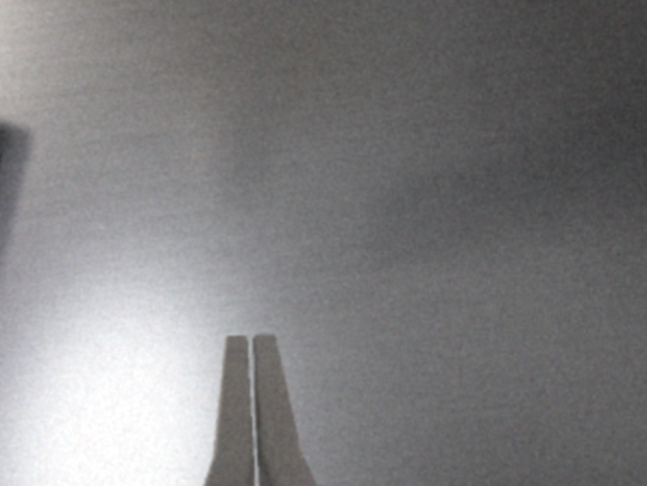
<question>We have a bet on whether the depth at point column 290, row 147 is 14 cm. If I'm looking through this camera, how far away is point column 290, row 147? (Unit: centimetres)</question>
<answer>Estimated at 13 cm.</answer>
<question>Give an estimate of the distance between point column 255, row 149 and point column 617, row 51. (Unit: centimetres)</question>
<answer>Just about 7 cm.</answer>
